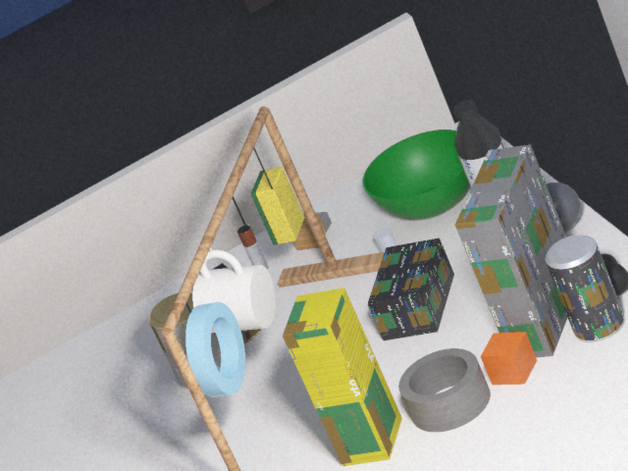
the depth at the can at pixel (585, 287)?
About 3.37 meters.

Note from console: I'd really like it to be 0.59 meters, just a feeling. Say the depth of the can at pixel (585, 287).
About 3.37 meters.

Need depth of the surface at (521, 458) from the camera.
About 3.28 meters.

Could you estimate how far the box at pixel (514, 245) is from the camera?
About 3.35 meters.

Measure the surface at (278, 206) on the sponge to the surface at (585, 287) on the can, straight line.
About 0.47 meters.

